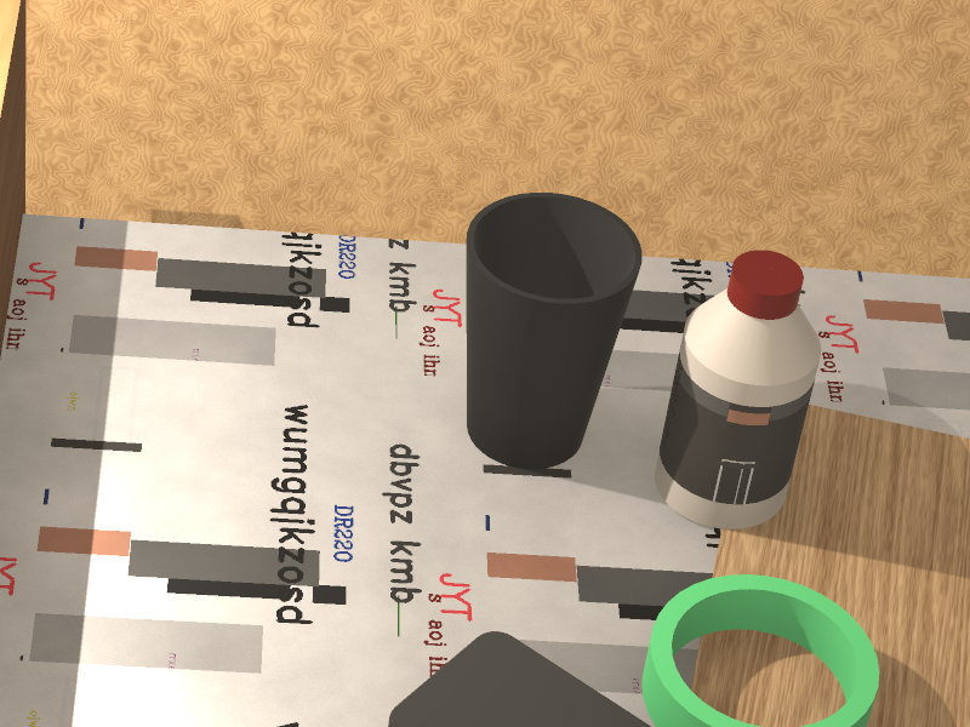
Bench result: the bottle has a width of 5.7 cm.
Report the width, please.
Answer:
5.7 cm
